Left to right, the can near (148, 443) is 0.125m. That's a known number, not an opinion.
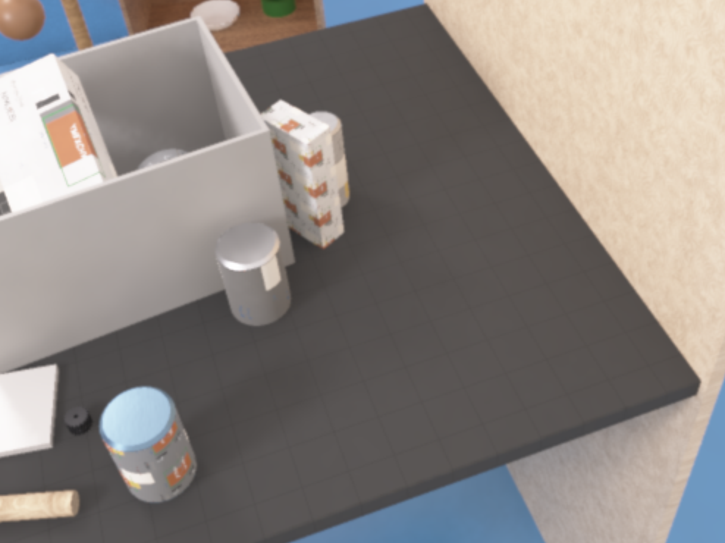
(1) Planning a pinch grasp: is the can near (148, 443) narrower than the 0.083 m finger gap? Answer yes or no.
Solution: no
